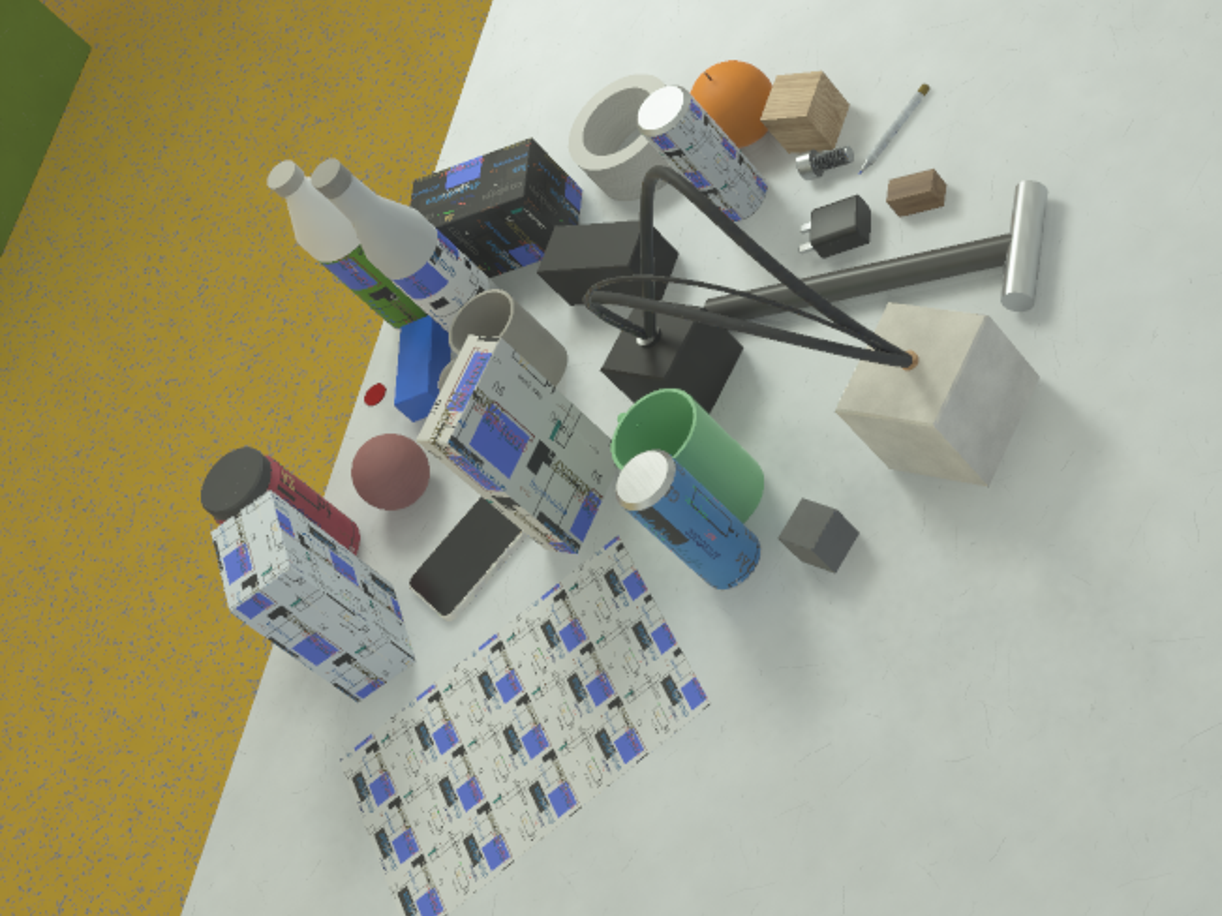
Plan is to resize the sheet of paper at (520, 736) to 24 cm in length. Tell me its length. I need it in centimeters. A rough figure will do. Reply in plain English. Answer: Estimated 29 cm.
